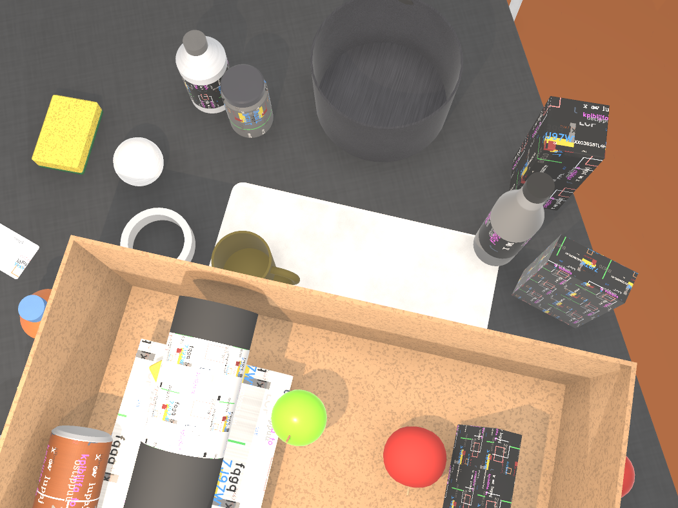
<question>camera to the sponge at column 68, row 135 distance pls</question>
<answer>0.987m</answer>
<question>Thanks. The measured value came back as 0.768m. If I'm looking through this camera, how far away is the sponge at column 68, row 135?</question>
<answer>0.768m</answer>
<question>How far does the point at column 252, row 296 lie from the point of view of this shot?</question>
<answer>0.642m</answer>
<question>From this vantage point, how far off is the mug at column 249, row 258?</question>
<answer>0.75m</answer>
